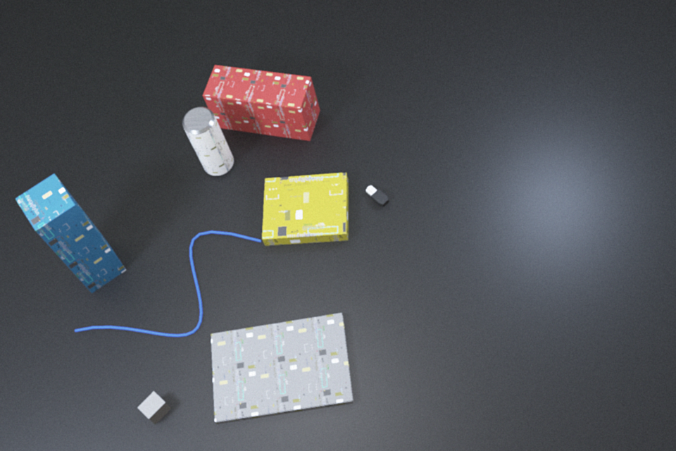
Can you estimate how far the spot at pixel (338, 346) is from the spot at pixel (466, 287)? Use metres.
0.22 m
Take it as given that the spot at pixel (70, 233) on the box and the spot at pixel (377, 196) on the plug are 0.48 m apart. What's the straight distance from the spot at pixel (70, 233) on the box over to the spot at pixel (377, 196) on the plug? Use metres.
0.48 m
